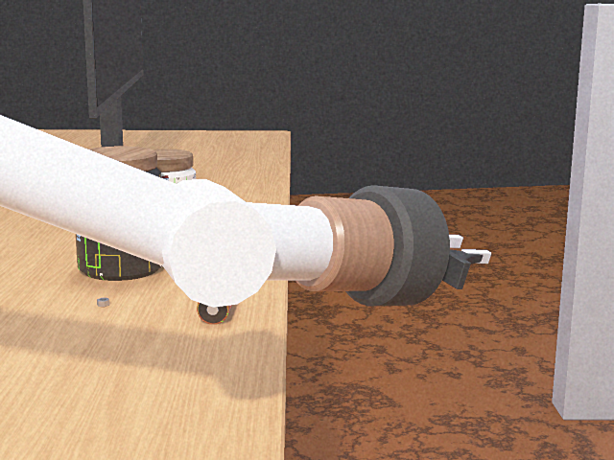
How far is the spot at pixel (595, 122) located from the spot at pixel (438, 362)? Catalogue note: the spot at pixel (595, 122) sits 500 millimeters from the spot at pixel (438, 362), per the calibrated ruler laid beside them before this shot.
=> 500 millimeters
